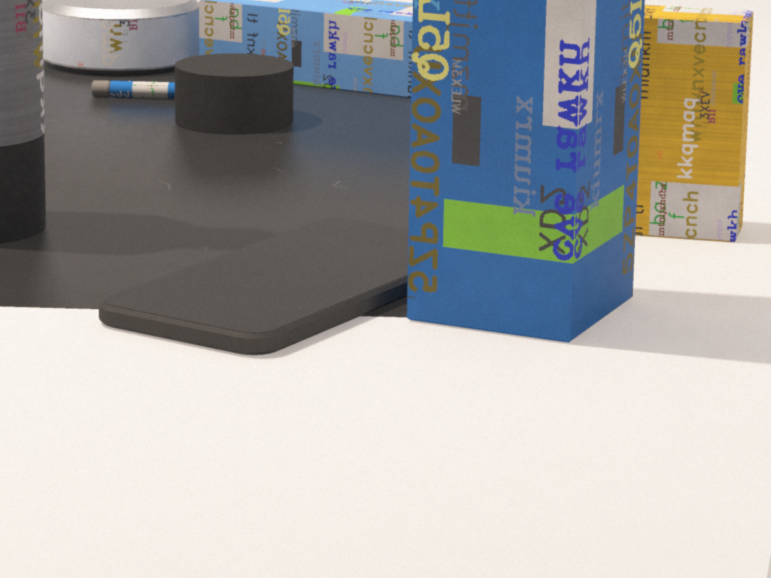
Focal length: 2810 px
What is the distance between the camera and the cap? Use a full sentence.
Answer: The camera sees the cap at a depth of 1.324 meters.
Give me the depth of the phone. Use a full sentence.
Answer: The phone sits 1.04 meters from the camera.
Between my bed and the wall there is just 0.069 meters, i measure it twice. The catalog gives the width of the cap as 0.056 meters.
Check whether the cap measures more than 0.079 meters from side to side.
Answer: no
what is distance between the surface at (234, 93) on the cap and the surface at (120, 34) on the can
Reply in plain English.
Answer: Straight-line distance, the surface at (234, 93) on the cap to the surface at (120, 34) on the can: 0.144 meters.
